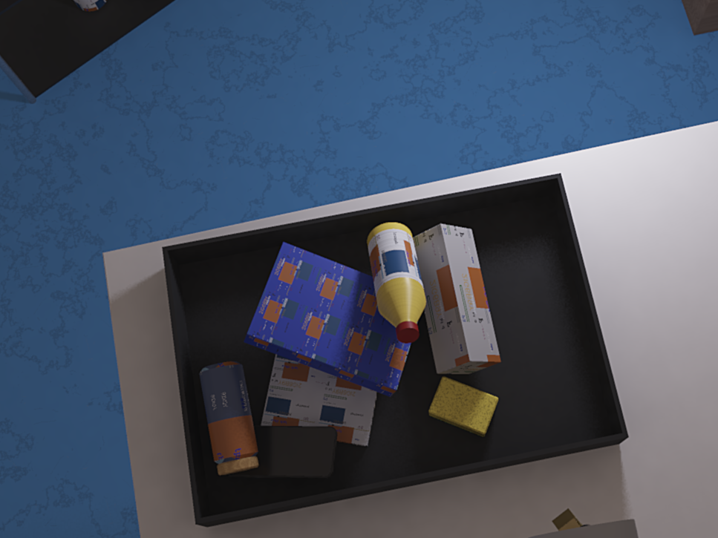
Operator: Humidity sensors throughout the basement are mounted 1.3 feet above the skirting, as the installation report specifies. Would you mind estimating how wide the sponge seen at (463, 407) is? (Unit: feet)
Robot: The span of the sponge seen at (463, 407) from edge to edge is 0.2 feet.
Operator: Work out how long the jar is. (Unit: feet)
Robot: The true length of the jar, not its pixel size, is 0.5 feet.
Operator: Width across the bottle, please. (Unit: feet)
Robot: The true width of the bottle is 0.2 feet.
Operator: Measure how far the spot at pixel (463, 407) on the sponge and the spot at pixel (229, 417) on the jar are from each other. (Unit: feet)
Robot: Between the spot at pixel (463, 407) on the sponge and the spot at pixel (229, 417) on the jar, the distance is 1.1 feet.
